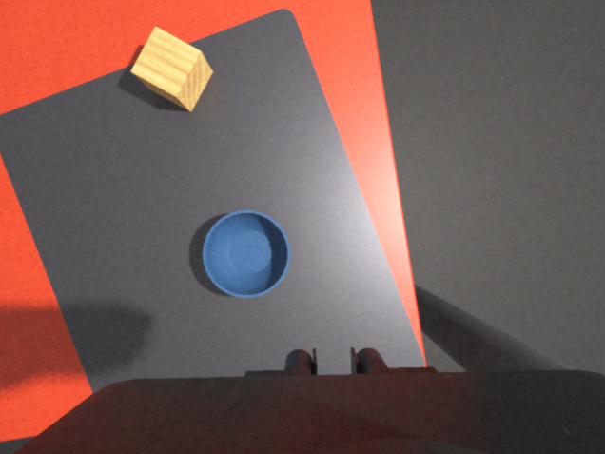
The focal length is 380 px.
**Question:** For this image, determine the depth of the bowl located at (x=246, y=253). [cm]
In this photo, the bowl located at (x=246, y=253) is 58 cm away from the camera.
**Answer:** 58 cm

